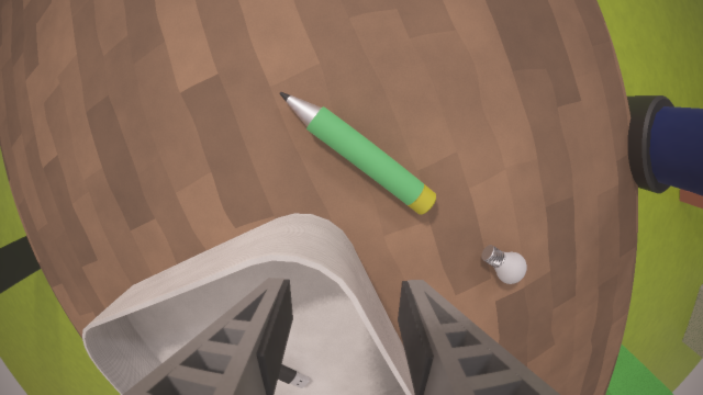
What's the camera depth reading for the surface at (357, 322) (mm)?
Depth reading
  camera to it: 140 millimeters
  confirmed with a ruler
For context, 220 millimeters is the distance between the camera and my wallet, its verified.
140
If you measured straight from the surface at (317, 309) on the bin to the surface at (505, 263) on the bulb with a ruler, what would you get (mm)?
94
